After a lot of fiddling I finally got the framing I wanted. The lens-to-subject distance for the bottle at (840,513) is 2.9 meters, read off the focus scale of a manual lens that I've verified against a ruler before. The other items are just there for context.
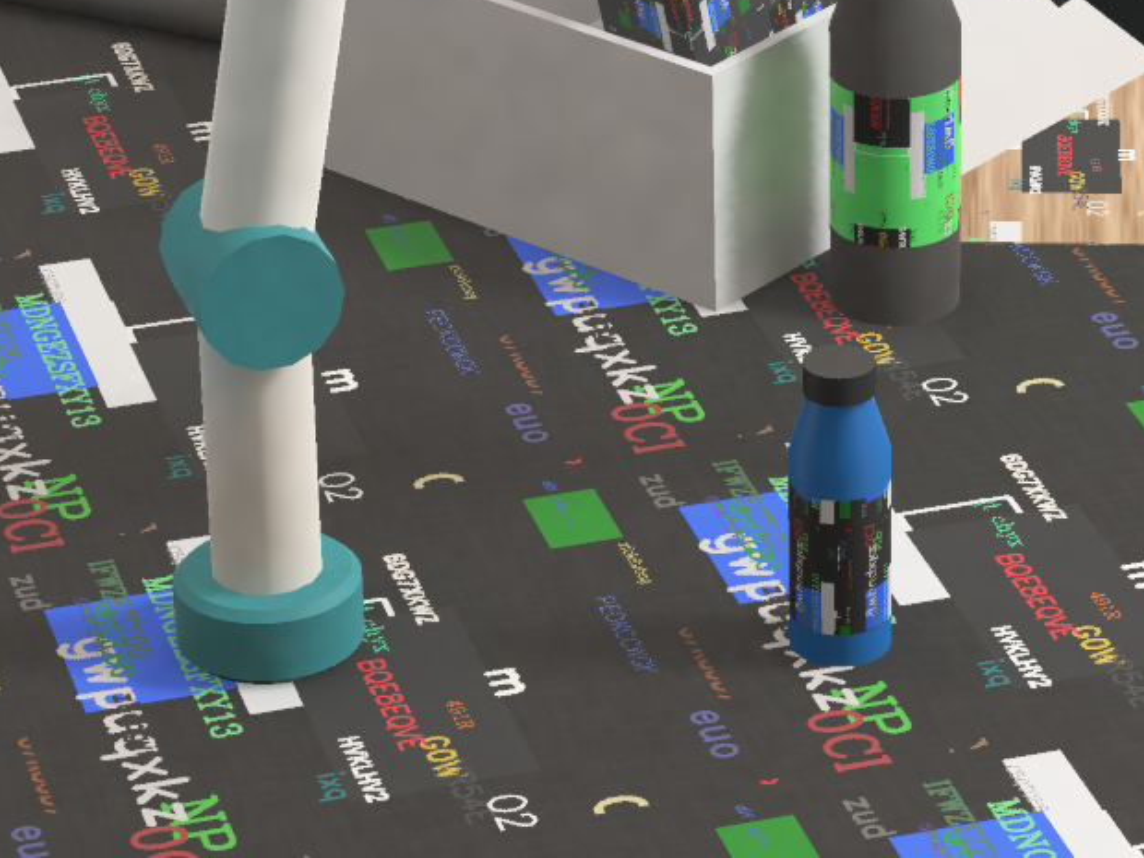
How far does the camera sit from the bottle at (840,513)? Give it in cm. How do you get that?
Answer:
Depth ~ 290.0 cm (given)
Answer: 290.0 cm
